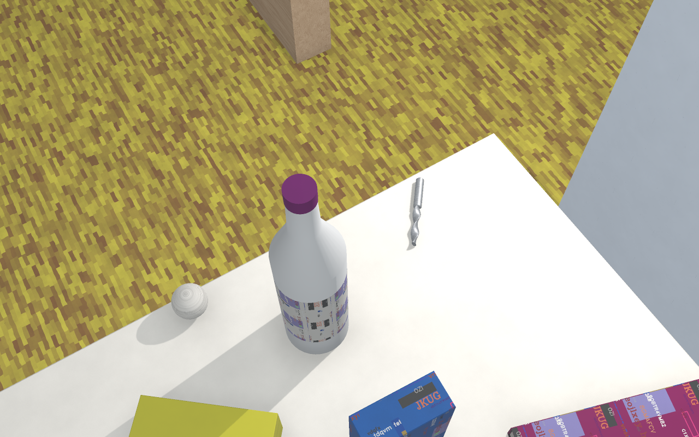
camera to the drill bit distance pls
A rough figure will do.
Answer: Looks like 0.94 metres.
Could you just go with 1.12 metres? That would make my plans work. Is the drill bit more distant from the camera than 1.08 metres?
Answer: No.
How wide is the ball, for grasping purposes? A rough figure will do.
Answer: roughly 0.04 metres
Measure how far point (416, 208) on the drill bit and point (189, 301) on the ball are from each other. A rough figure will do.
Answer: Roughly 0.31 metres in a straight line.
